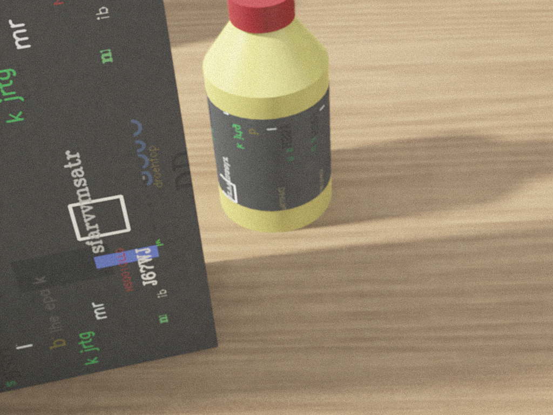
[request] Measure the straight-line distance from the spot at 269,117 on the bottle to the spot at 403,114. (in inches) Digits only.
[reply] 5.5
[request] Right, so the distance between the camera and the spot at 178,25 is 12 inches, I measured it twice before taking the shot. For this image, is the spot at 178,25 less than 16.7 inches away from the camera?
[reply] Yep
